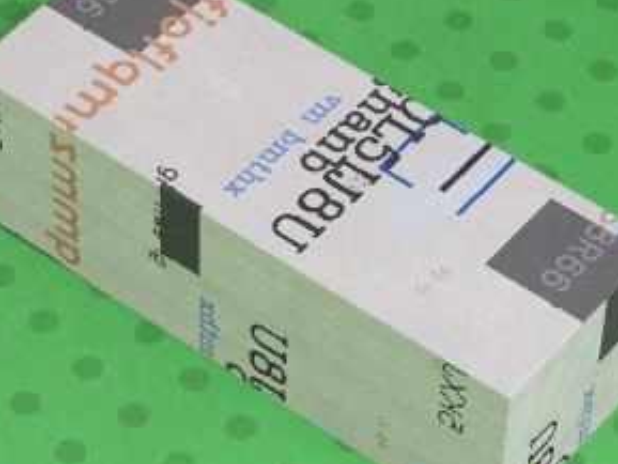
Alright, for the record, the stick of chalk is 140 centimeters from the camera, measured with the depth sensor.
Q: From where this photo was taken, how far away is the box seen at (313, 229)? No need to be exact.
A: ~103 centimeters
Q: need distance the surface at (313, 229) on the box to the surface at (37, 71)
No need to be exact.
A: ~11 centimeters
